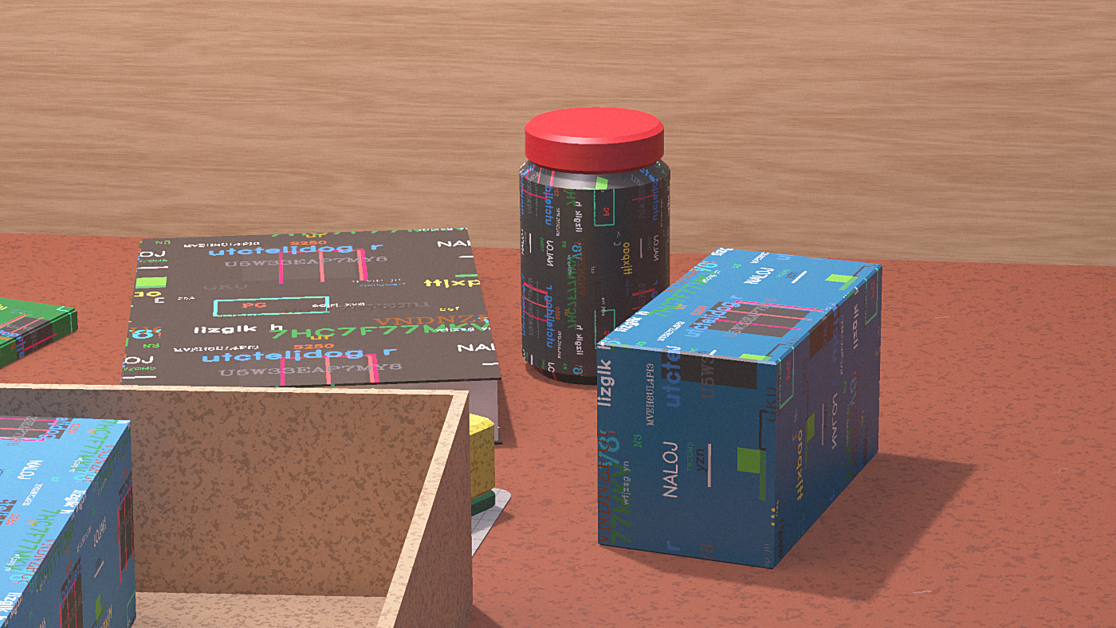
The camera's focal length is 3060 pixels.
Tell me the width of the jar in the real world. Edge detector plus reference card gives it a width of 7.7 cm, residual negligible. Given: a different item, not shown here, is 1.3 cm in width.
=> 7.7 cm
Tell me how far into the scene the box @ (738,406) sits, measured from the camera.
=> 133.1 cm
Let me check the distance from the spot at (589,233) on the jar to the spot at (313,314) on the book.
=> 15.4 cm
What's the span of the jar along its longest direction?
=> 14.5 cm
